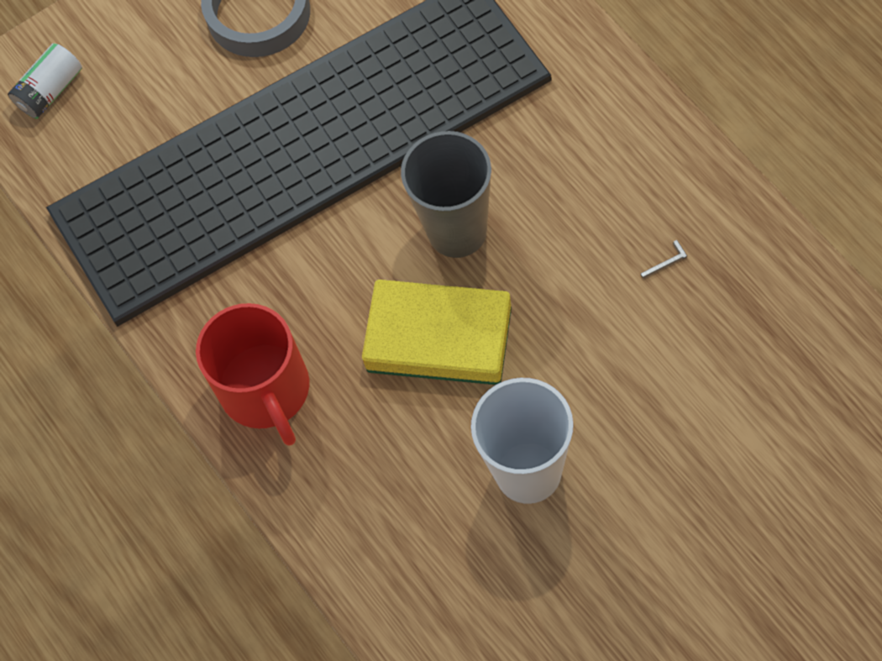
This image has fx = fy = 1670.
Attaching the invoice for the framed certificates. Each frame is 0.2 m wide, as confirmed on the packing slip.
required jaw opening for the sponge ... 0.08 m
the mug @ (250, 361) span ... 0.11 m
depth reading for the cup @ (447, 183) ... 1.41 m
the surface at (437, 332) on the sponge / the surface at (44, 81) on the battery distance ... 0.43 m
